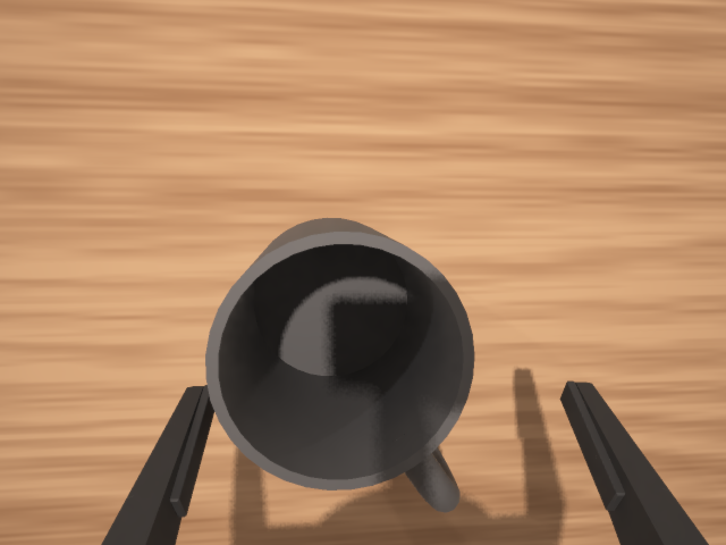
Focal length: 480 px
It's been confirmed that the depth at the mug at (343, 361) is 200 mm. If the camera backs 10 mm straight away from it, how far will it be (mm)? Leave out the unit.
210

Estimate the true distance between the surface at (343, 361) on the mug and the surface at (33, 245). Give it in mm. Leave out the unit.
128

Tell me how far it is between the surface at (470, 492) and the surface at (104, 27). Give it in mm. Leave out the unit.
241

